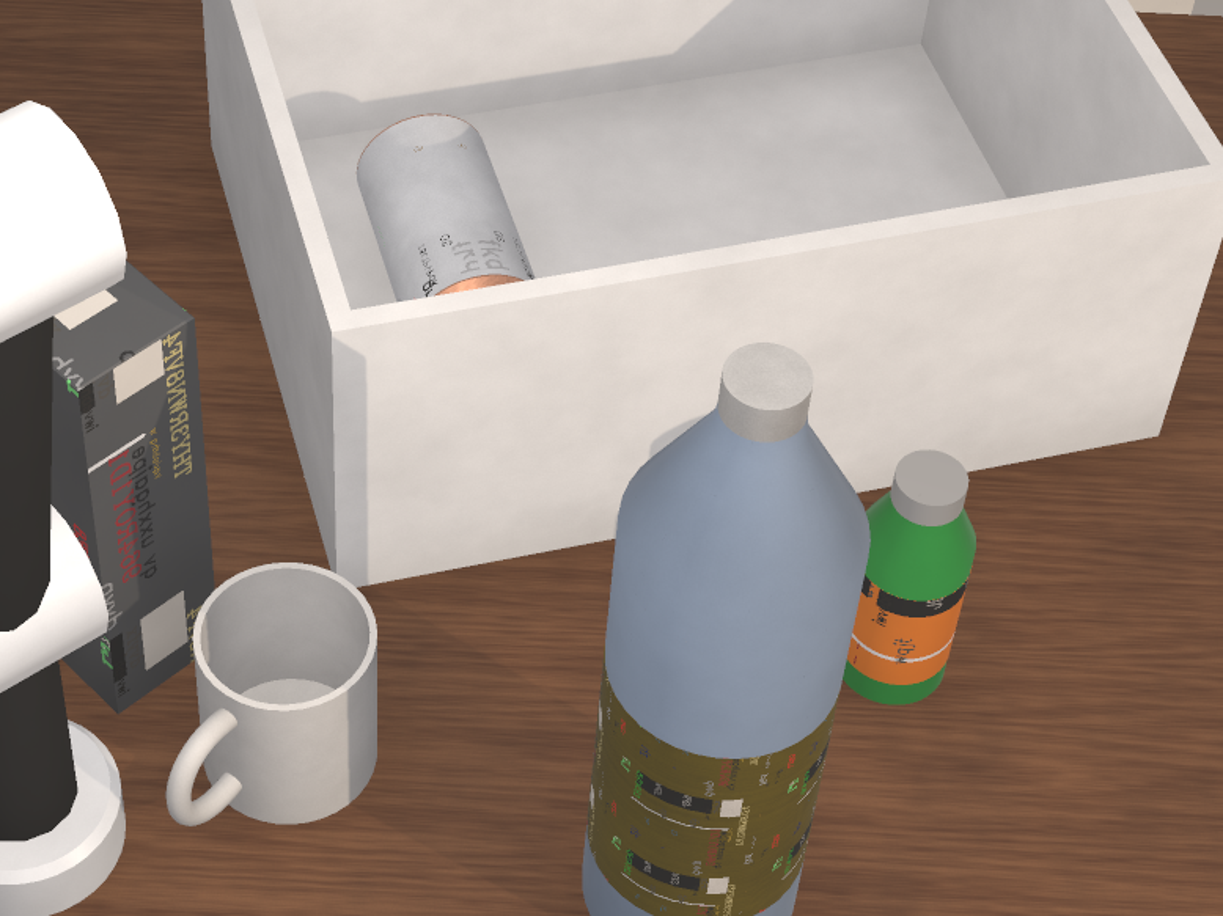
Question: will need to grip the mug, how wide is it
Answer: About 7.2 centimeters across.

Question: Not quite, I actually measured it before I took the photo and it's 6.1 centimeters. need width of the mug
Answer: It's 6.1 centimeters.

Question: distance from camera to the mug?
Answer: That's 98.7 centimeters.

